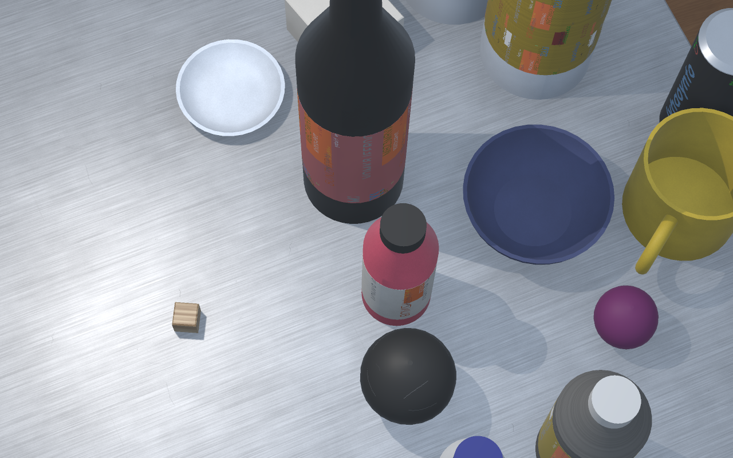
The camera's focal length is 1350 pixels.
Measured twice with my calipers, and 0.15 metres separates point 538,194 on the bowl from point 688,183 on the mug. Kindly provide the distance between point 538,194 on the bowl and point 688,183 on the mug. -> The Euclidean distance from point 538,194 on the bowl to point 688,183 on the mug measures 0.15 metres.
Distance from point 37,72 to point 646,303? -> The vector from point 646,303 to point 37,72 has a length of 0.65 metres.
